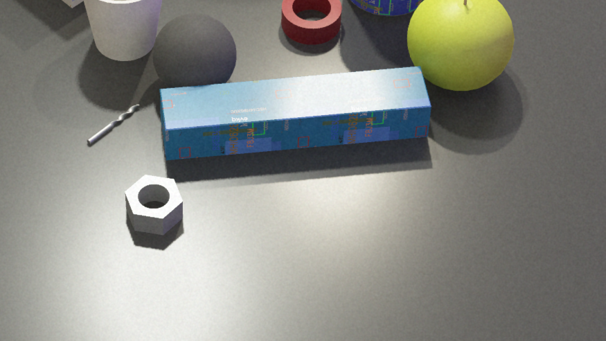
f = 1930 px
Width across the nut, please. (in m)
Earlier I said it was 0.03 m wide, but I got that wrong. In reality, the nut is 0.04 m wide.
